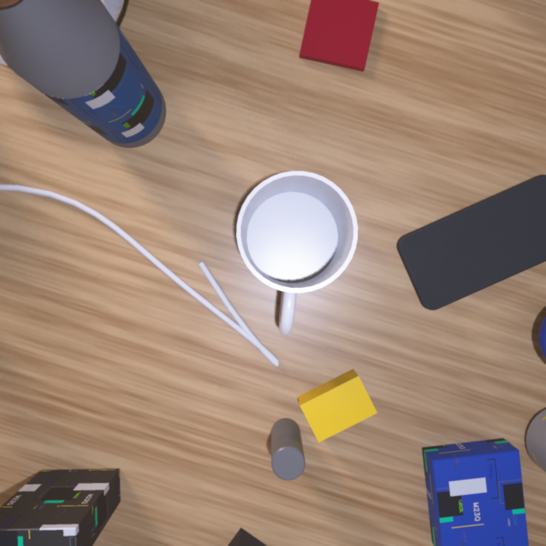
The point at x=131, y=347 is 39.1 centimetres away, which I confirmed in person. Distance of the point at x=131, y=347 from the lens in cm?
39.1
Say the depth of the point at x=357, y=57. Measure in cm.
37.8
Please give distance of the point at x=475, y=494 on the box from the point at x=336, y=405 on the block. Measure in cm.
13.9
